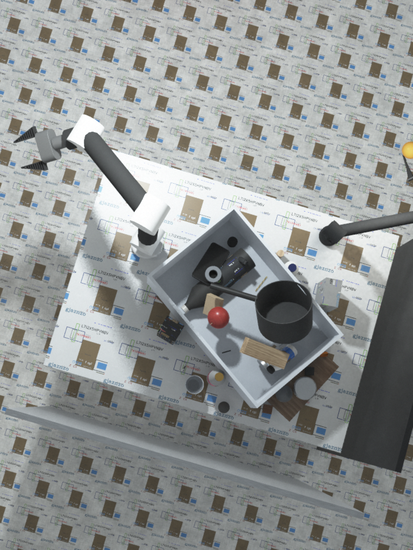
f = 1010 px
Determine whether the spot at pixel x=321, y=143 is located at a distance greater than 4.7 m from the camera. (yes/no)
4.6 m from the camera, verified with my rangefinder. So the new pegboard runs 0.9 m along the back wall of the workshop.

No.

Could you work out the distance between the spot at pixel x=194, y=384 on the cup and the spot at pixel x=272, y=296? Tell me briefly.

I get 0.4 m.

